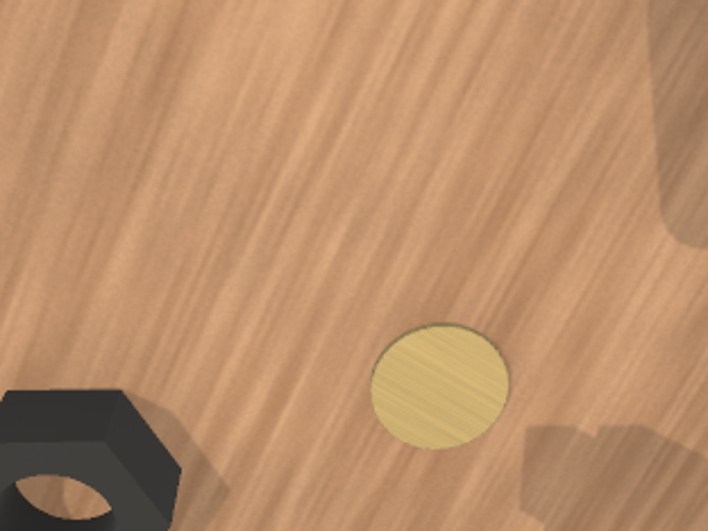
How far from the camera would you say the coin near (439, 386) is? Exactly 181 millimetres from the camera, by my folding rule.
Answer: 181 millimetres
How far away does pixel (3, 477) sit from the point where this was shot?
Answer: 166 millimetres
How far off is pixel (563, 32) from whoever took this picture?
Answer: 161 millimetres
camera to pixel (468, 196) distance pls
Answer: 170 millimetres
